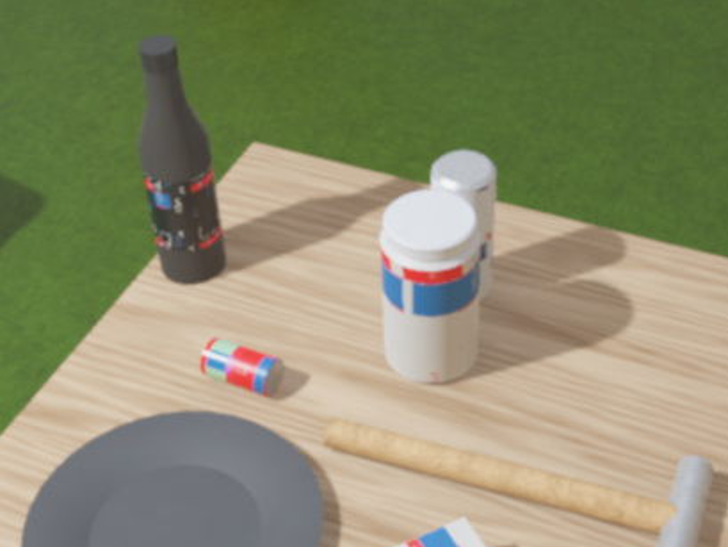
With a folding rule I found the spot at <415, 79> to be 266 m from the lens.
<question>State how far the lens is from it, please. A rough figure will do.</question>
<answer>That 266 m doesn't fit this picture. I'd estimate 266 cm.</answer>
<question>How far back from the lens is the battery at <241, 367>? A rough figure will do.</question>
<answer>approximately 108 cm</answer>
